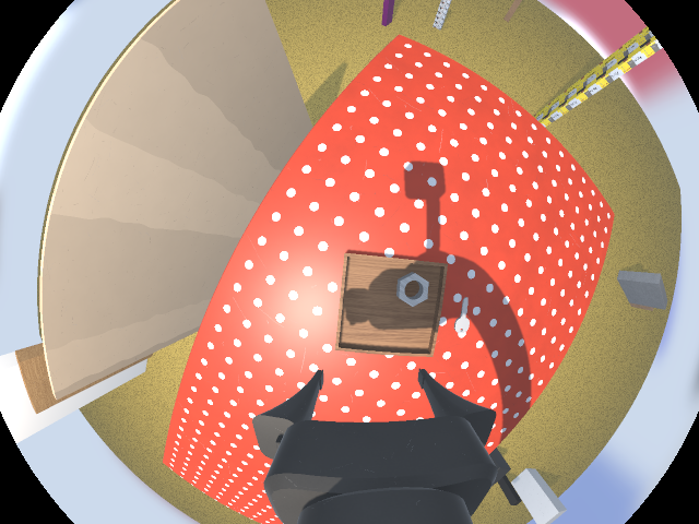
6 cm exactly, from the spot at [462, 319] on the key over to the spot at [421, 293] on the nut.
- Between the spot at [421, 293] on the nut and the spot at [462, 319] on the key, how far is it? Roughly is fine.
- 6 cm
